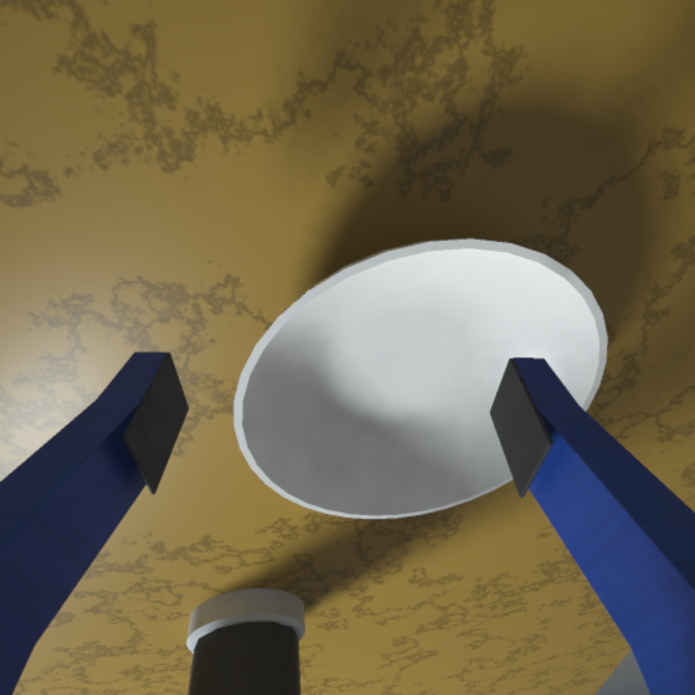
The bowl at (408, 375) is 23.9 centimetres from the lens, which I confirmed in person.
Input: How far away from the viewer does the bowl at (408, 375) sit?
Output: 23.9 centimetres
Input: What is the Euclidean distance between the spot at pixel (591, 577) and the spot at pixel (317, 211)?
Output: around 16 centimetres
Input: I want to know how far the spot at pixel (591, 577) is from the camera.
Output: around 10.6 centimetres
